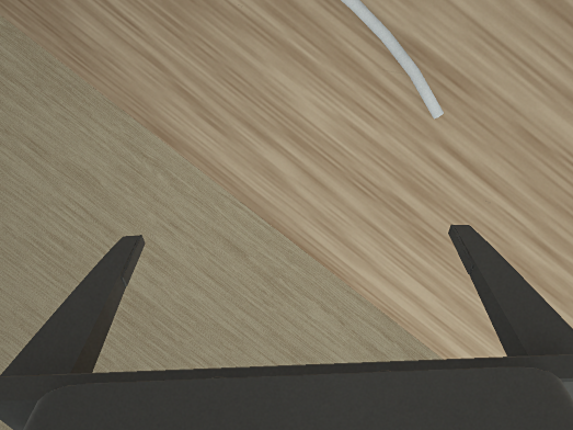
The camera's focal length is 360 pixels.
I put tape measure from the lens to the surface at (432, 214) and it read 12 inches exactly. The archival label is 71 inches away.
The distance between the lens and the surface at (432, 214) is 12 inches.
